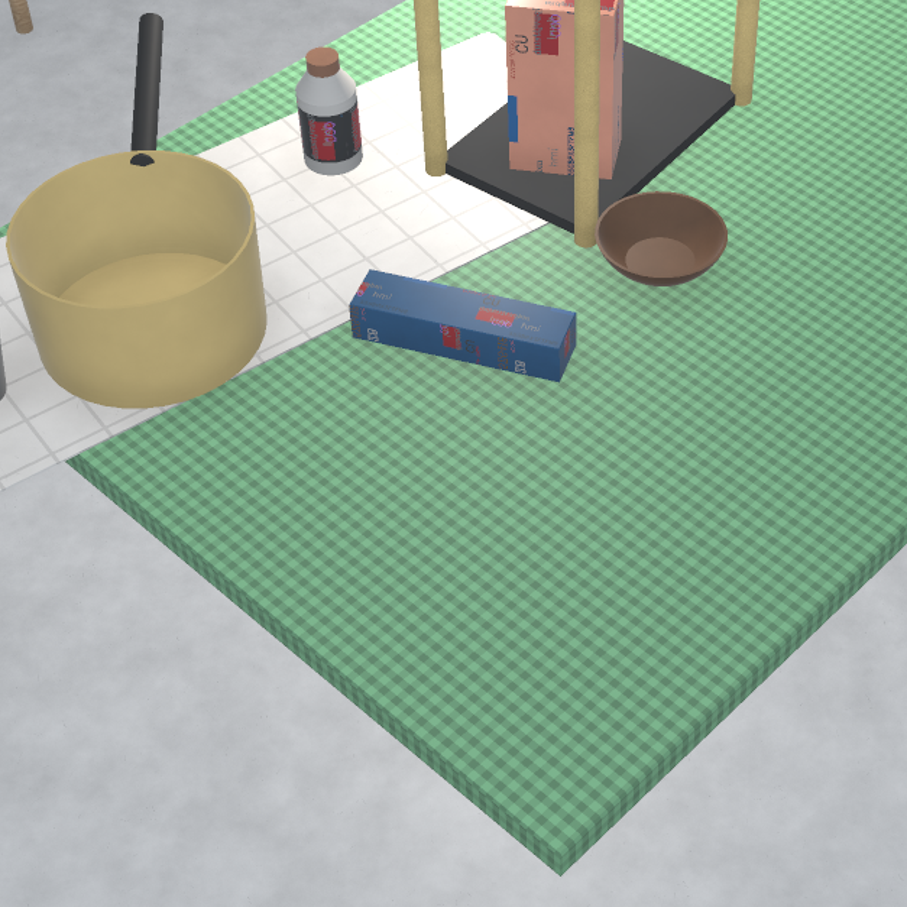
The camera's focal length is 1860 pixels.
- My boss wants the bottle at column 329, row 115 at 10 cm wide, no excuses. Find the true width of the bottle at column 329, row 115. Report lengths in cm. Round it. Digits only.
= 5
